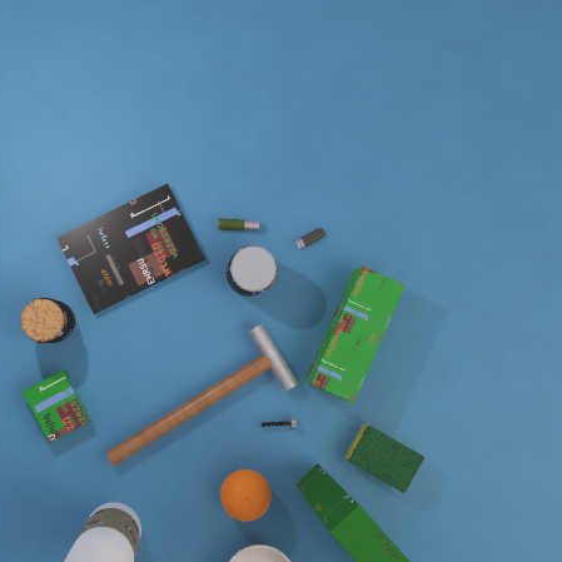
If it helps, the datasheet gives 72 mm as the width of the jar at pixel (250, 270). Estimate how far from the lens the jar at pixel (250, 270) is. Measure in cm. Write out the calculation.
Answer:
True size = 7.2 cm (from the question)
Endpoints: (227, 270), (275, 270)
Apparent size = 275 - 227 = 48 px
Focal length ≈ 760 px
Distance = focal length · true size / apparent size = 760 · 7.2 / 48 = 114.0 cm
